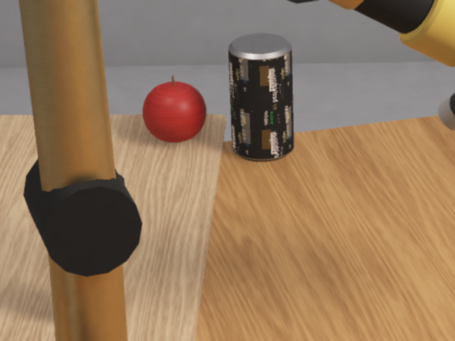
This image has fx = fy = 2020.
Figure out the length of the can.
That's around 0.13m.

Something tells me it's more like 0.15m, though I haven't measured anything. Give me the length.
0.13m.

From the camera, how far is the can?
2.08m or so.

